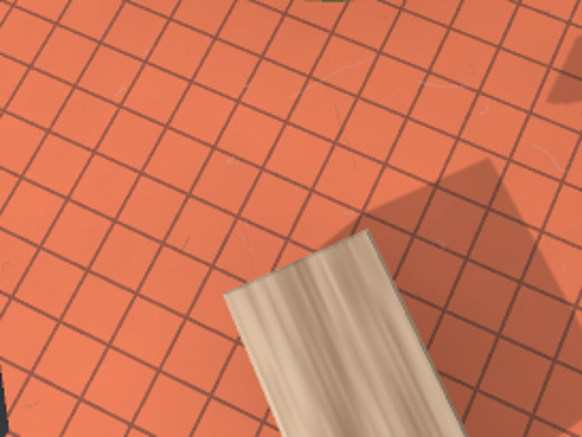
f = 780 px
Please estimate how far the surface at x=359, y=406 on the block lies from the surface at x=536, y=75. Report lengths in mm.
102 millimetres.
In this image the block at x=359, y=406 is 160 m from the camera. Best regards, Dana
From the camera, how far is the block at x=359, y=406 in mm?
That 160 m doesn't fit this picture. I'd estimate 159 millimetres.
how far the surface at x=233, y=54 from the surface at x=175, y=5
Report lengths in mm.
22 millimetres.
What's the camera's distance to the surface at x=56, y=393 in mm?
193 millimetres.
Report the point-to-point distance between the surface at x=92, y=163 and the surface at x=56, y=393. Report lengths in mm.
59 millimetres.
